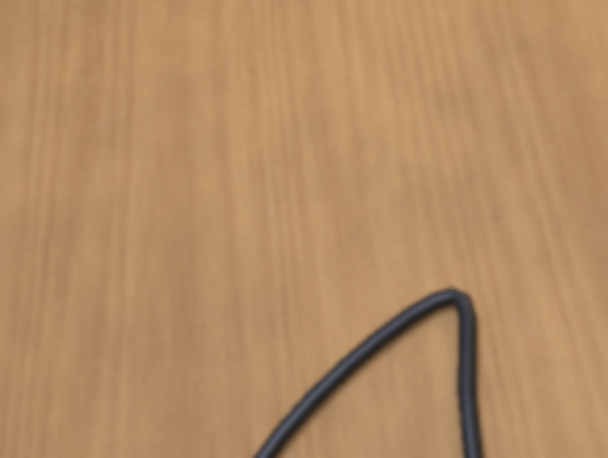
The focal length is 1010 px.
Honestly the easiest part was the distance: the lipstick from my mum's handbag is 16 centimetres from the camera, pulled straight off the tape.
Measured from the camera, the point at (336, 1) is 33.2 centimetres away.
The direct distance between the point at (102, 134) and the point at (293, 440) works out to 12.4 centimetres.
